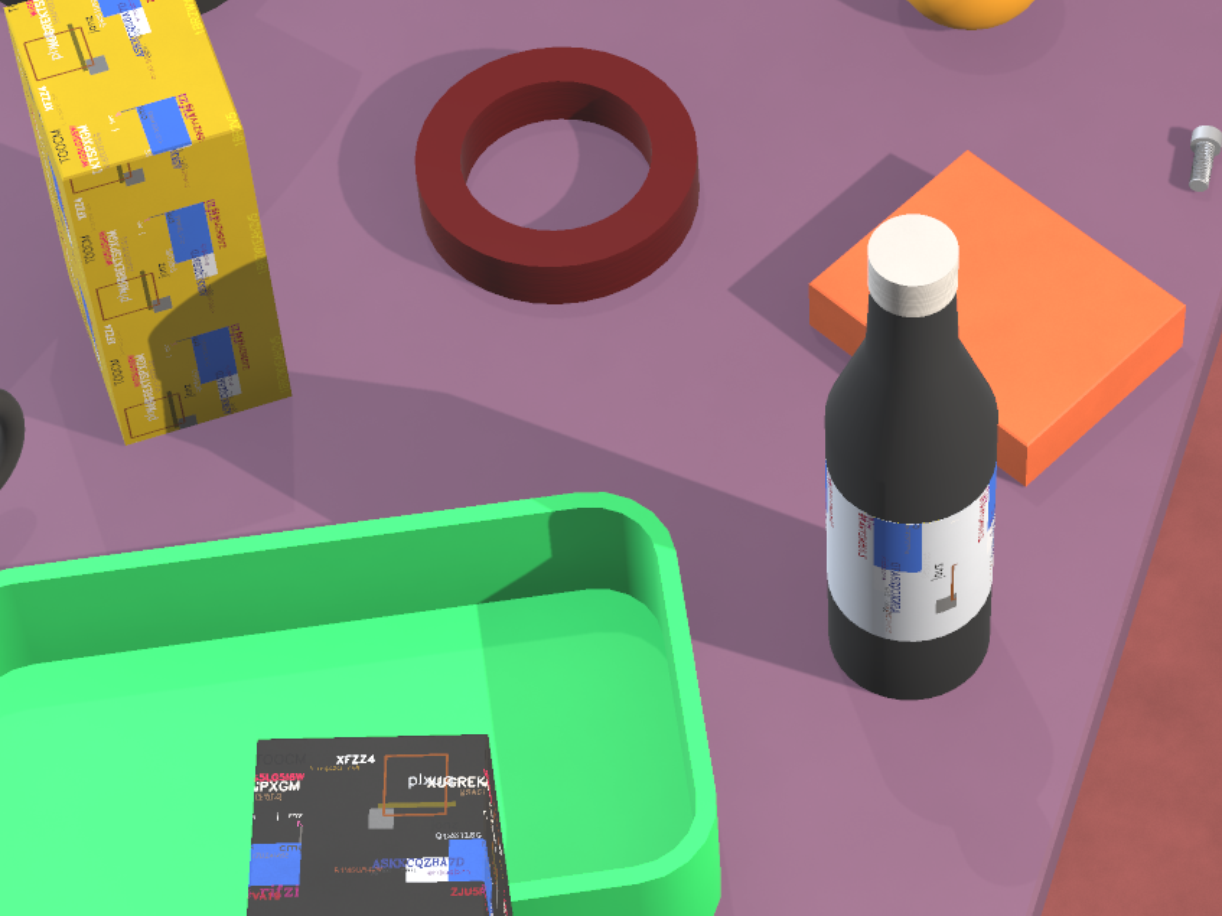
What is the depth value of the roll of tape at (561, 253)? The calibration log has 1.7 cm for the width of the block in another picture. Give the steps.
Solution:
Actual size ≈ 11.0 cm
Edge pixels: (418, 189), (697, 161)
Size in the image = √((697 - 418)² + (189 - 161)²) = 280 px
Focal length ≈ 4430 px
Distance = focal length × actual size / size in the image = 4430 × 11.0 / 280 = 174.0 cm
